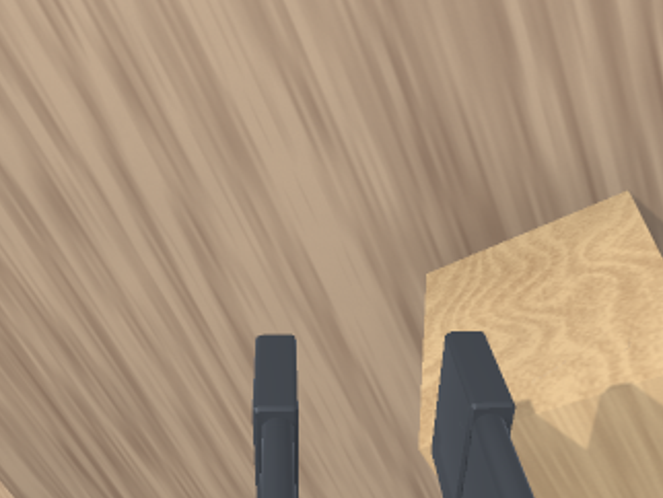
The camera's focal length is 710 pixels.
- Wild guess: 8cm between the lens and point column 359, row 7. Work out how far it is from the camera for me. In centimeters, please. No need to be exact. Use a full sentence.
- The range from the camera to point column 359, row 7 is 19cm.
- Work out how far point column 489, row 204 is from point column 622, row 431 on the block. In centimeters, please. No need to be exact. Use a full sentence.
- The segment joining point column 622, row 431 on the block and point column 489, row 204 has a length of 8cm.
